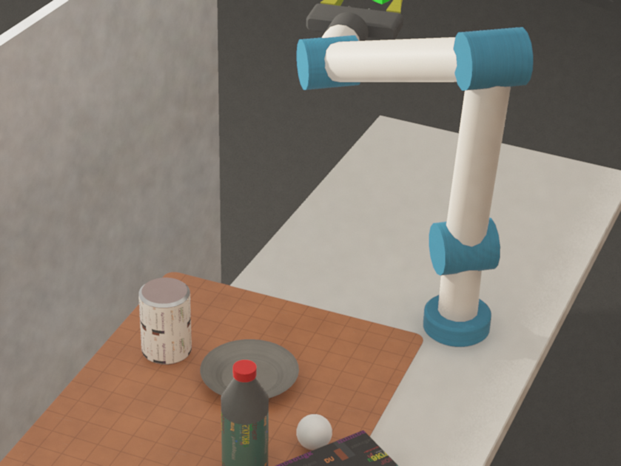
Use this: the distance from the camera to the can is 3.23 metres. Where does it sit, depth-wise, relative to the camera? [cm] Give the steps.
Depth ≈ 323.0 cm (from the question)
There's nothing to calculate: the depth is 323.0 cm.
